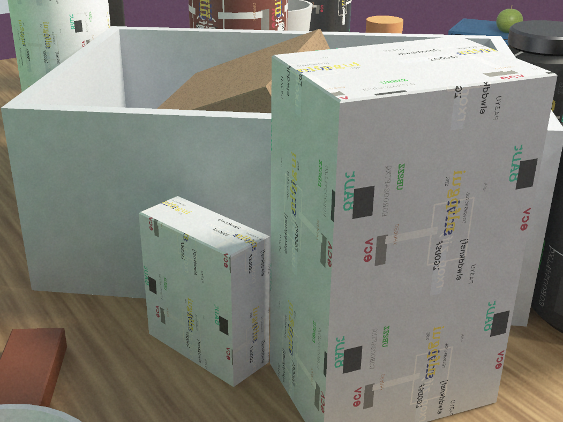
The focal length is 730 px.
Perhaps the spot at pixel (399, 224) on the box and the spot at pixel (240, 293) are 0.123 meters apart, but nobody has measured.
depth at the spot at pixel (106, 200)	0.419 meters
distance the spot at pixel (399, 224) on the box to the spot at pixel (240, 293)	0.096 meters
